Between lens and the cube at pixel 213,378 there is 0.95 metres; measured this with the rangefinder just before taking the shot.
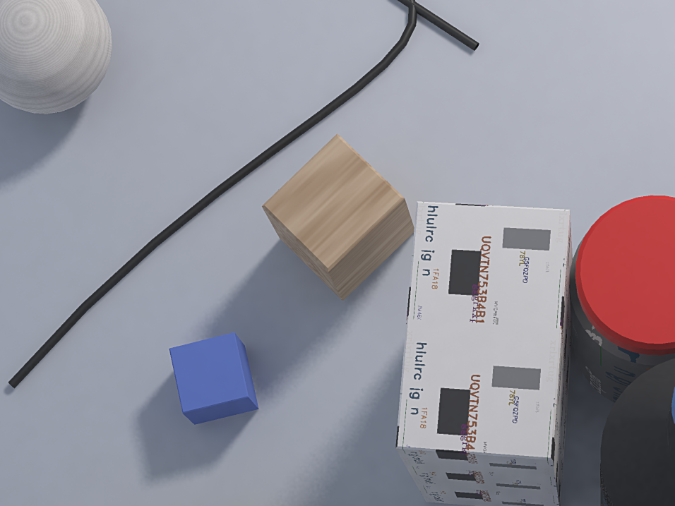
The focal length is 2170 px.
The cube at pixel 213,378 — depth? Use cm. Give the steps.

Distance = 95.0 cm (as stated)
Answer: 95.0 cm
